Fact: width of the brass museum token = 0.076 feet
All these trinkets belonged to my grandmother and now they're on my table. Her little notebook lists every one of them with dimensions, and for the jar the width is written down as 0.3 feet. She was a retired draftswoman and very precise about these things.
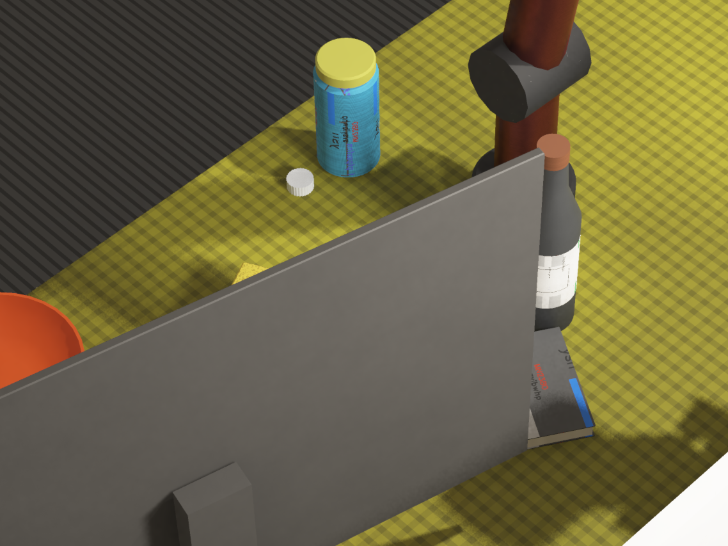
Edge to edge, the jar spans 0.3 feet.
